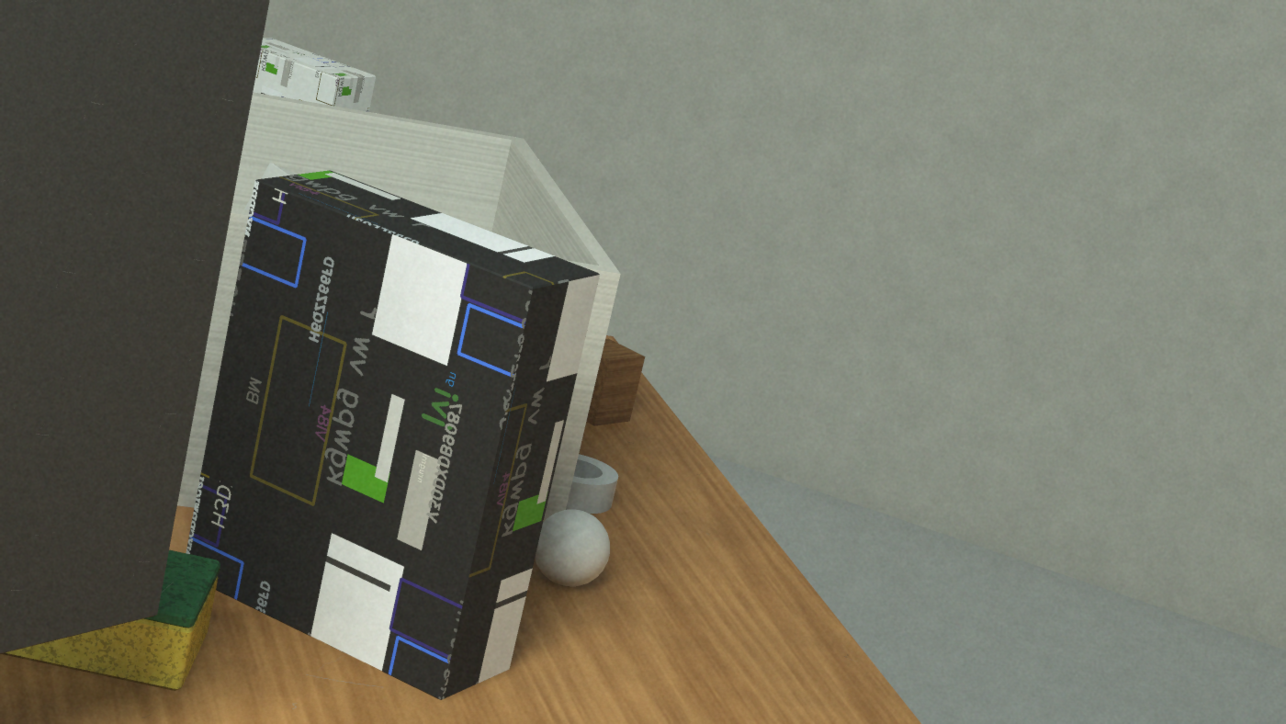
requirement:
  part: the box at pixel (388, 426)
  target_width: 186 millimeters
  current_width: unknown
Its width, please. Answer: 178 millimeters.
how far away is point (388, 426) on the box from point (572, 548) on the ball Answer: 193 millimeters.
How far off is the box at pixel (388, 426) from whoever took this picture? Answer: 1192 millimeters.
